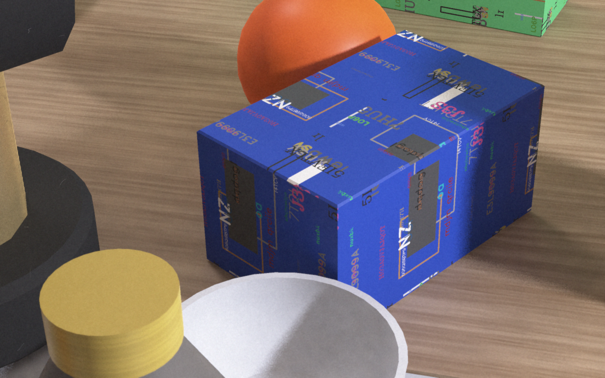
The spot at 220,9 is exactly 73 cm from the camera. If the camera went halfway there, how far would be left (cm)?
36.5 cm.
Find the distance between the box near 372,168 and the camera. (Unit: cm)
About 45 cm.
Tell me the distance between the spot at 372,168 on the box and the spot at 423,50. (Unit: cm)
About 10.2 cm.
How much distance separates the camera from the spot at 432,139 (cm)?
About 46.7 cm.
